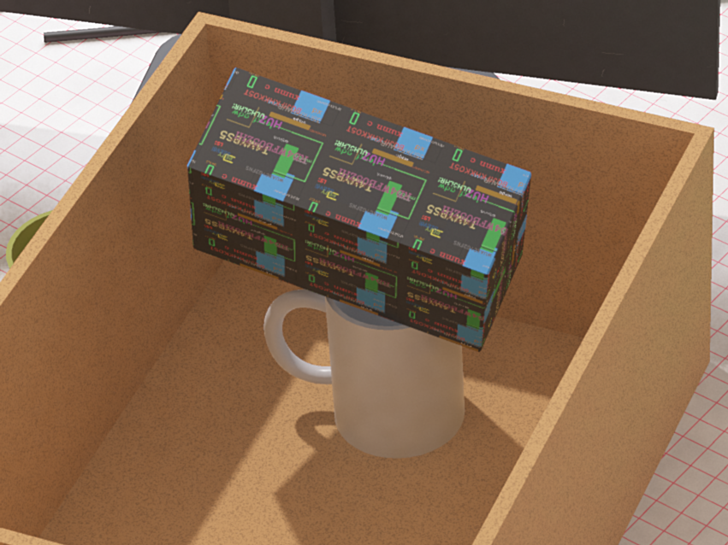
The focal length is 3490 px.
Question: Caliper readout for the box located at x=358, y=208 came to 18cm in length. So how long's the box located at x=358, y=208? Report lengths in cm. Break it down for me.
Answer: True span = 18.0 cm (as stated)
There's nothing to calculate: the length is 18.0 cm.
